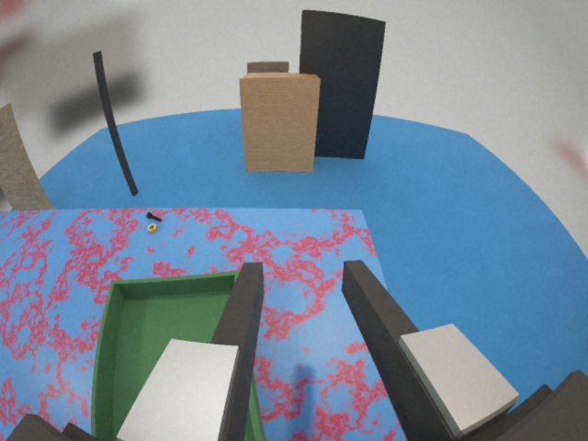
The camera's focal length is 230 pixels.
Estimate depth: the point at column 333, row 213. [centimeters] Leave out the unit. 31.5
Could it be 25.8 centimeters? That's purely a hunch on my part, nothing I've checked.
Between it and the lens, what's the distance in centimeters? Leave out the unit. 31.5
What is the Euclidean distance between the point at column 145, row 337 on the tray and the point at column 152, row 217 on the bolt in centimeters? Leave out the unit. 17.7
